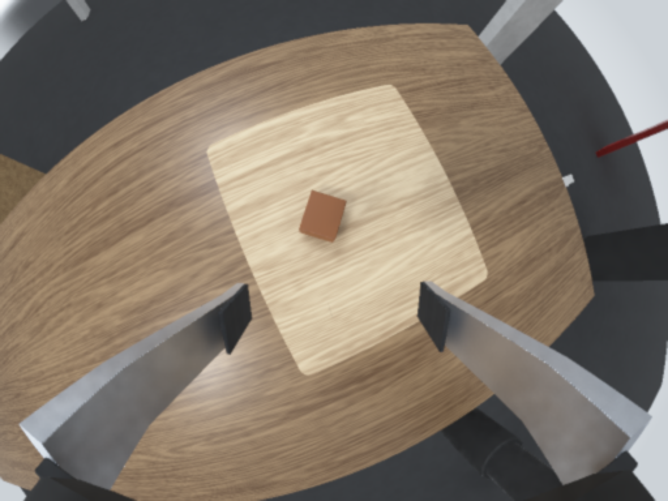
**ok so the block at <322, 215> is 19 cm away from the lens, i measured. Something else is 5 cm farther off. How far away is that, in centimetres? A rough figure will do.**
24 cm.

